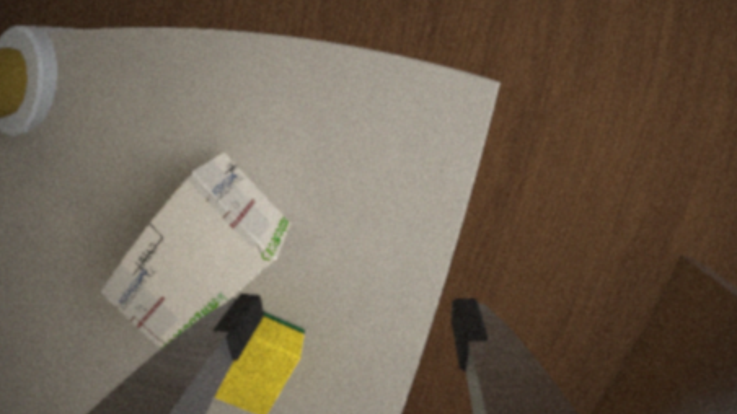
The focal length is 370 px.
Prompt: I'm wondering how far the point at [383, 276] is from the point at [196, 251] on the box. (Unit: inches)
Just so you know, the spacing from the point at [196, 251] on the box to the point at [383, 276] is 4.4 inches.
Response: 4.4

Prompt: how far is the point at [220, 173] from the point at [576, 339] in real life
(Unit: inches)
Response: 41.2

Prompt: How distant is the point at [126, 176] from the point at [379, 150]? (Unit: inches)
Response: 6.2

